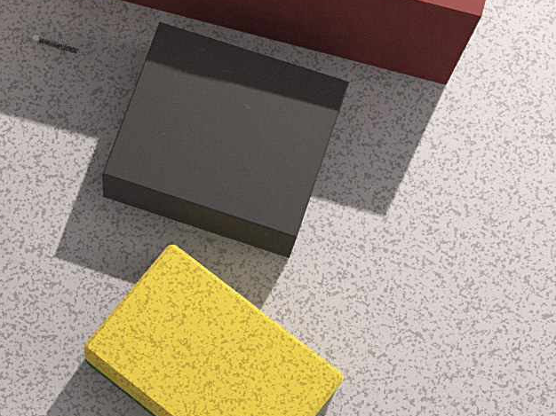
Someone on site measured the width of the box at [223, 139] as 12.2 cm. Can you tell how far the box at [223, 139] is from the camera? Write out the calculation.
Physical size = 12.2 cm (as stated)
Opposite edges: (128, 106), (318, 170)
Size in pixels = √((318 − 128)² + (170 − 106)²) = 200 px
Focal length ≈ 1460 px
Depth = focal length × physical size / size in pixels = 1460 × 12.2 / 200 = 89.1 cm
